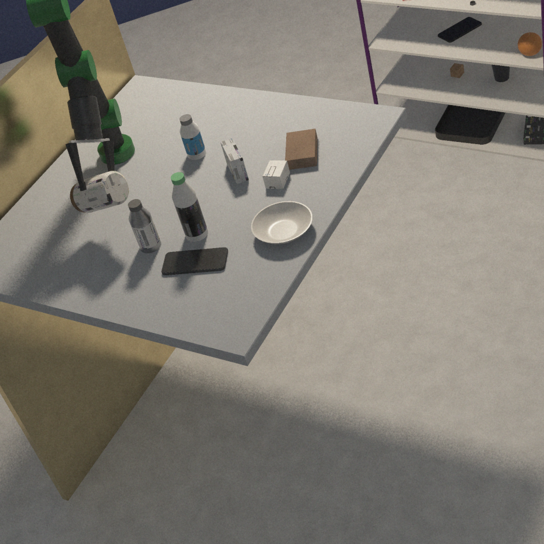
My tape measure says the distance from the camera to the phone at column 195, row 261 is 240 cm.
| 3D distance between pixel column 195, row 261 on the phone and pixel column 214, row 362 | 111 cm. |
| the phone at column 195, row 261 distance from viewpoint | 240 cm. |
